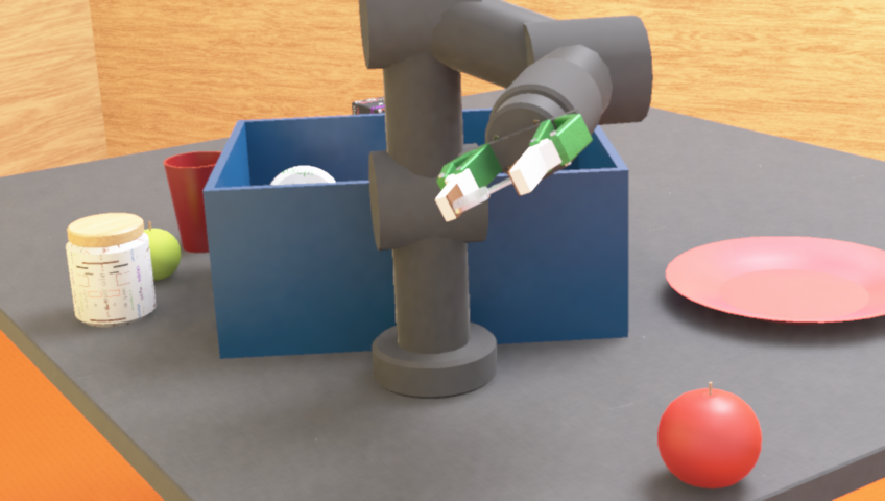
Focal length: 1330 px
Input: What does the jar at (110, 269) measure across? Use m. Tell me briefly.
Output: Probably around 0.081 meters.
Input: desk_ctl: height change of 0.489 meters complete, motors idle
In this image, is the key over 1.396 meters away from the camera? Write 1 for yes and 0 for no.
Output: 0
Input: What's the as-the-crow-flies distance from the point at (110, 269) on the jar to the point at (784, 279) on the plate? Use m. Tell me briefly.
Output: Around 0.713 meters.
